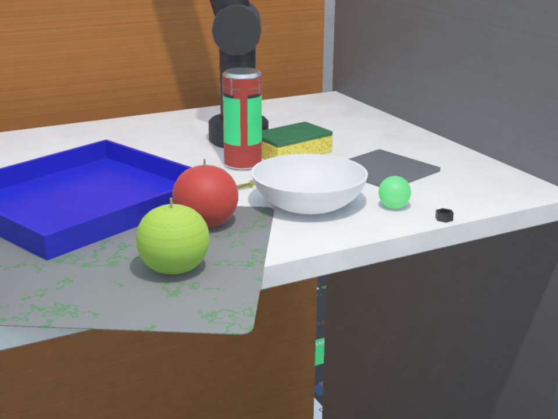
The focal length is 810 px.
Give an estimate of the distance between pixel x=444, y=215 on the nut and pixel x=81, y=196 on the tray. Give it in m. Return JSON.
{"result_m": 0.45}
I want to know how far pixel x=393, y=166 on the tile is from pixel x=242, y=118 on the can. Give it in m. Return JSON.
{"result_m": 0.22}
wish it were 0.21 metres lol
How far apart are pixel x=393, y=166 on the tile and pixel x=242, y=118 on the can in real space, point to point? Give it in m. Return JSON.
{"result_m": 0.22}
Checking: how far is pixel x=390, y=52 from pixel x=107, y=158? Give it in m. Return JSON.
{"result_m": 0.51}
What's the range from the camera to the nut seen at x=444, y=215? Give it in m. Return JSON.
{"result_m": 0.96}
